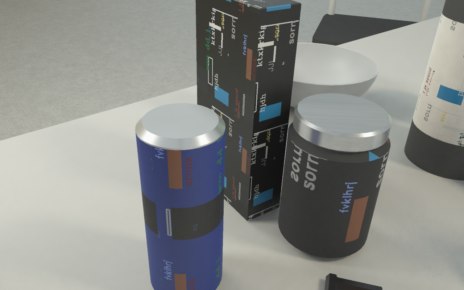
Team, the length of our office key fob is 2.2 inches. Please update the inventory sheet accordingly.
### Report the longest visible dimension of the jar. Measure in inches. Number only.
5.1

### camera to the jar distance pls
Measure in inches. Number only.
11.5

